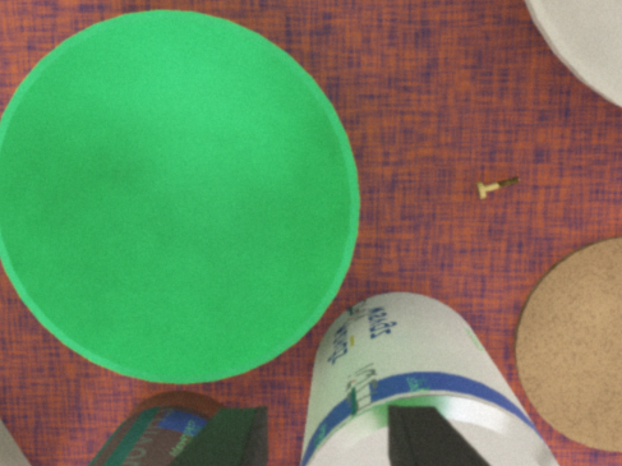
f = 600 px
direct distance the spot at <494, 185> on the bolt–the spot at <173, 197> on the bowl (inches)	5.3
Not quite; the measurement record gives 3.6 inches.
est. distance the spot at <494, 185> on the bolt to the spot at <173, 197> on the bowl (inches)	3.6
